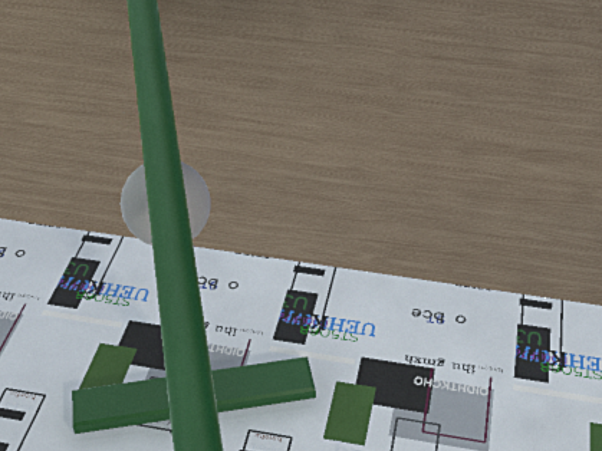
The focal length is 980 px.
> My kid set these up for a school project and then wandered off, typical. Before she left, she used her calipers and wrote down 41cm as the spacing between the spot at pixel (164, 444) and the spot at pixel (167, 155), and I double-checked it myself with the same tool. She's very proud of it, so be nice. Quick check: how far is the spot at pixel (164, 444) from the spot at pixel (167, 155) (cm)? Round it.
I get 41cm.
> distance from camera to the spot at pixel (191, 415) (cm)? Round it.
It's 33cm away.
